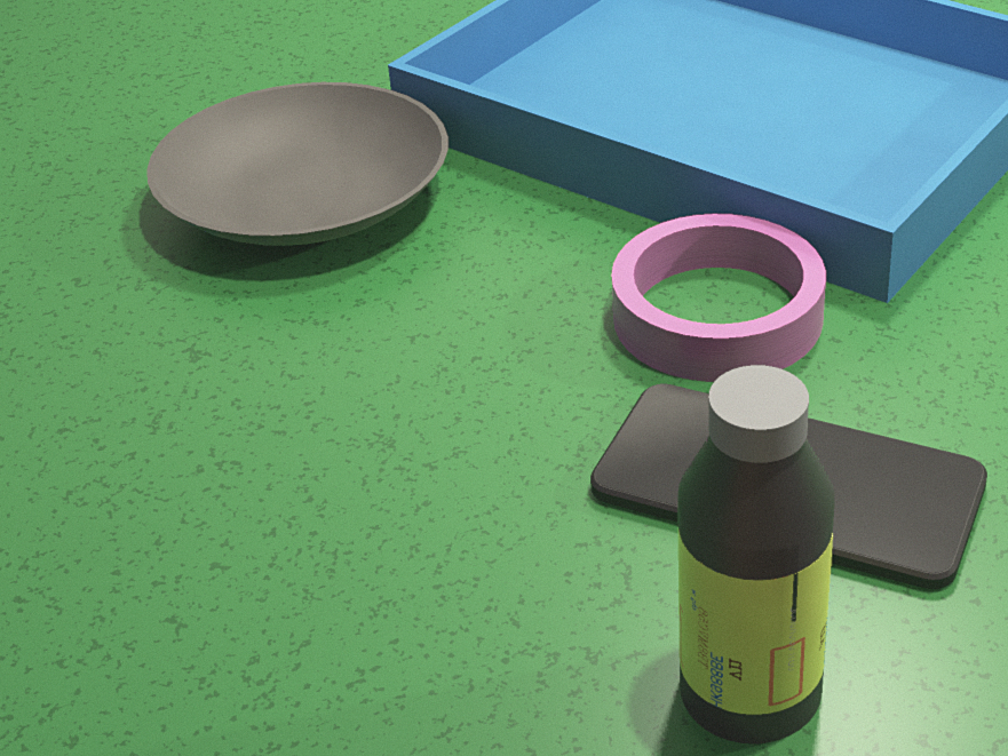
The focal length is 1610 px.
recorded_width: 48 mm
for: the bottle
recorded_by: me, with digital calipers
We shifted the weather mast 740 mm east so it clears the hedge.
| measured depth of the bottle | 493 mm |
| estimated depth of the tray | 903 mm |
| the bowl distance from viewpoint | 844 mm |
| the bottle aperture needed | 48 mm |
